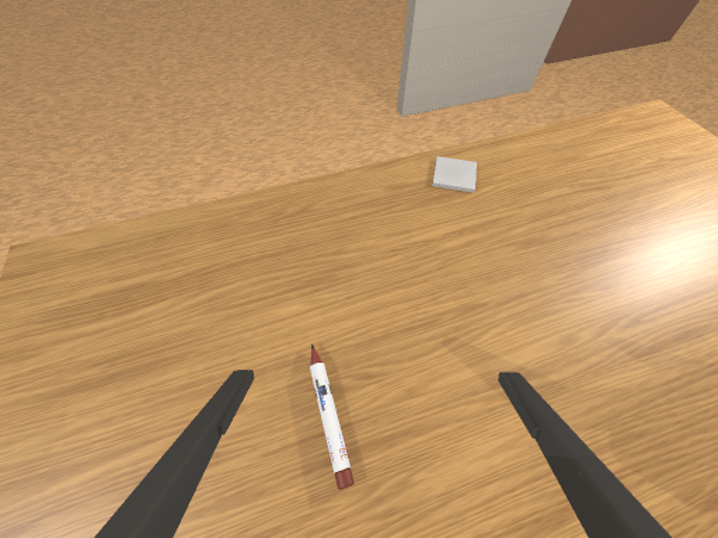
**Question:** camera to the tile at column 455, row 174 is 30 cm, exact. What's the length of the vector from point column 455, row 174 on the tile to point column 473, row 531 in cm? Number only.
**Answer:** 26.7

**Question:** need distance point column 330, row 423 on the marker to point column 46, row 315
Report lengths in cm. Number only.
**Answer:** 22

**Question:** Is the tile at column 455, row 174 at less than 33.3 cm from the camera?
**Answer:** yes

